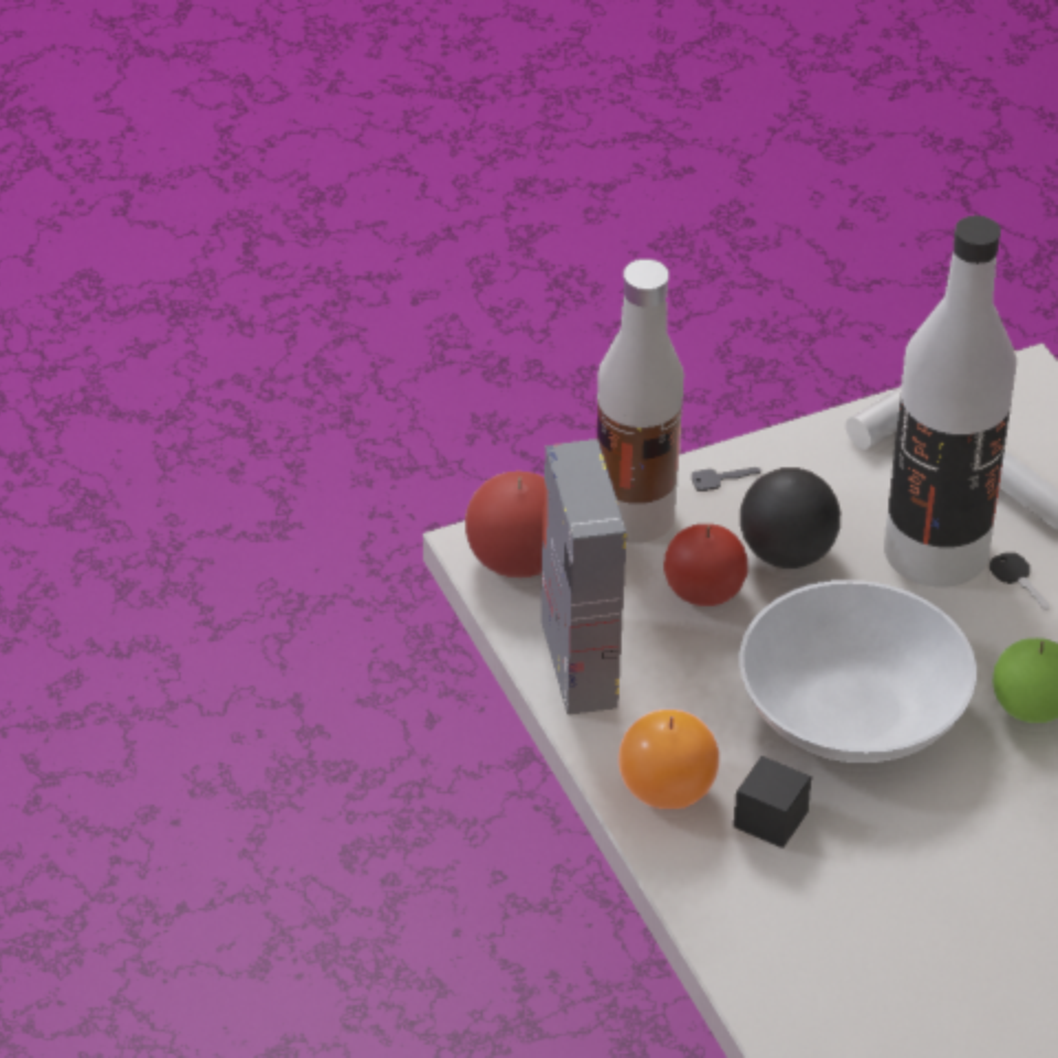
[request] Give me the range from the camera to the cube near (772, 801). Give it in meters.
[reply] 2.51m
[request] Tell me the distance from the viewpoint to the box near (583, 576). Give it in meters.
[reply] 2.52m
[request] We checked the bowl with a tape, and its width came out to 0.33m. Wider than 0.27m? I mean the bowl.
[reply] yes
